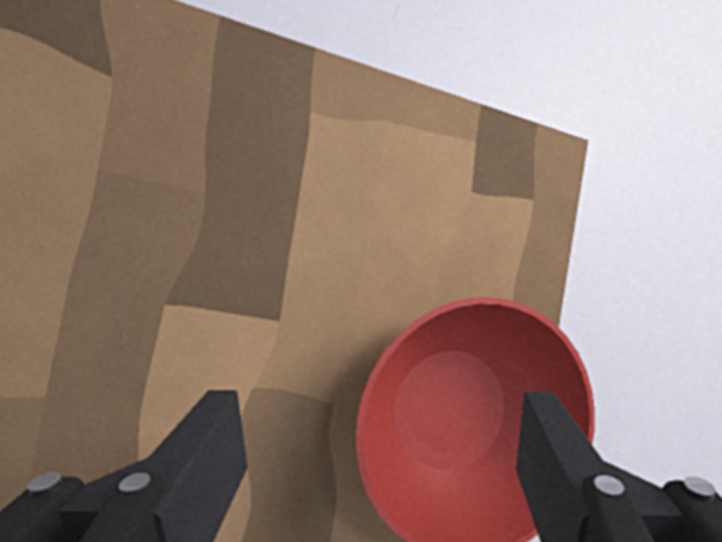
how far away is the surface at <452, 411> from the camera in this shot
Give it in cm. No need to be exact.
It's 24cm away.
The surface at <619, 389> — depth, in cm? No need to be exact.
The surface at <619, 389> sits about 27cm away.
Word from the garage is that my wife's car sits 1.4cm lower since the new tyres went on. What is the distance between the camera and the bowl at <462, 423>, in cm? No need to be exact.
25cm, roughly.
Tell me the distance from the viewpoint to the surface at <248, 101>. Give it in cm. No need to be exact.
Maybe 24cm.
